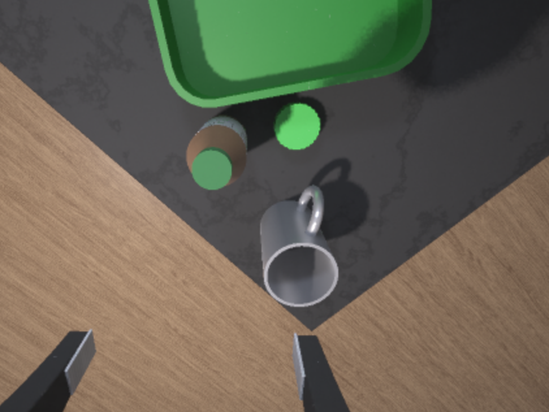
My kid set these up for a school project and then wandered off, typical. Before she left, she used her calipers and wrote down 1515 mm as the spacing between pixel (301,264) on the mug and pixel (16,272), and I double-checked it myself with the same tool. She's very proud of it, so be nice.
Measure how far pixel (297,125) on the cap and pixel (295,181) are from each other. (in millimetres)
69

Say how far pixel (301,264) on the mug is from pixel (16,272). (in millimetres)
1515

